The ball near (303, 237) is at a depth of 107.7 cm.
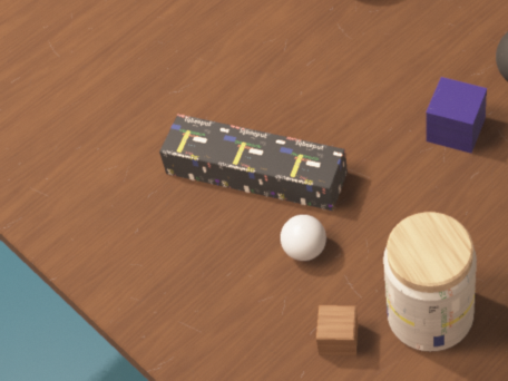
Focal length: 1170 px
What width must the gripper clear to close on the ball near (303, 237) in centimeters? around 4.2 centimetres
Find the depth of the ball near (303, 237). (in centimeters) 107.7 centimetres
